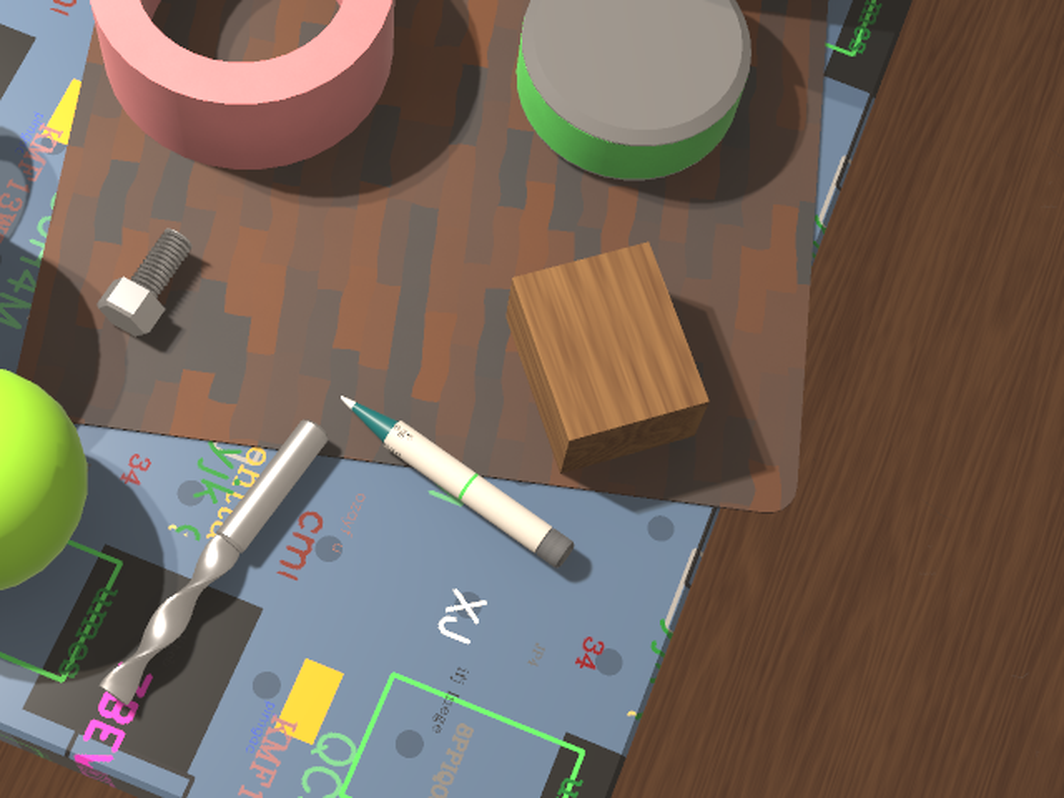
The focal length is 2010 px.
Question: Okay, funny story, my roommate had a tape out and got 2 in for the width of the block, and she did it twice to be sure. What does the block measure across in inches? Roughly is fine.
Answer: 2

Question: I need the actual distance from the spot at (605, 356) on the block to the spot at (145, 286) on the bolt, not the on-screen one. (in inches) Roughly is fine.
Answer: 6

